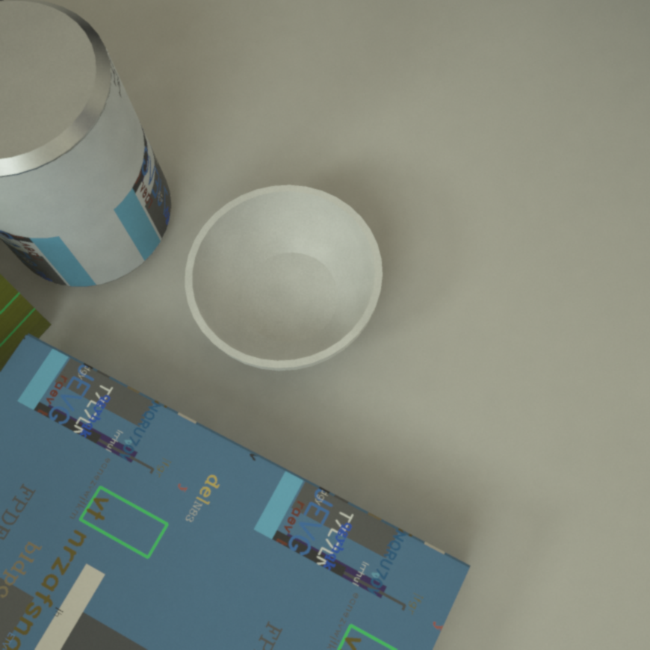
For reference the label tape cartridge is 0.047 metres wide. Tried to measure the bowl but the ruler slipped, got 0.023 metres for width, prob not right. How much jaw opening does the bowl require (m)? I'd put it at 0.08 metres.
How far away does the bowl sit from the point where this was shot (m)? 0.408 metres, roughly.
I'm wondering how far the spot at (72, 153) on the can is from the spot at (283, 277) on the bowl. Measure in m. 0.118 metres or so.
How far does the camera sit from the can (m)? Around 0.319 metres.
